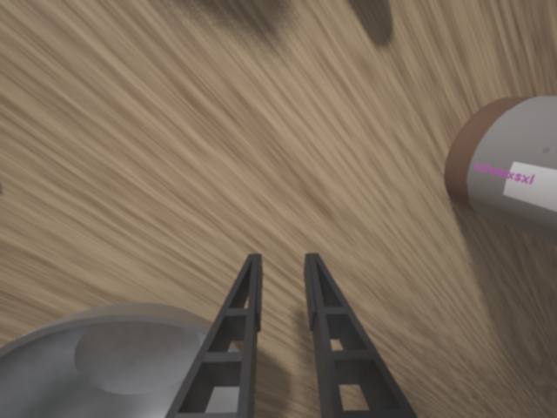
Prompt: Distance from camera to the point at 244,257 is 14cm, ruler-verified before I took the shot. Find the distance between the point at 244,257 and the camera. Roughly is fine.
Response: 14cm.

